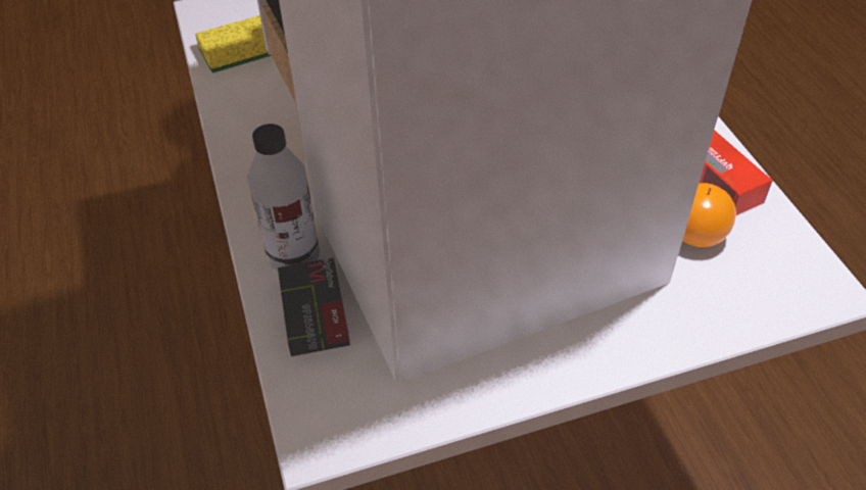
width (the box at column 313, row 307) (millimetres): 57
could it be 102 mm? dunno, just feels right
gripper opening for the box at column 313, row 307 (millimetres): 57
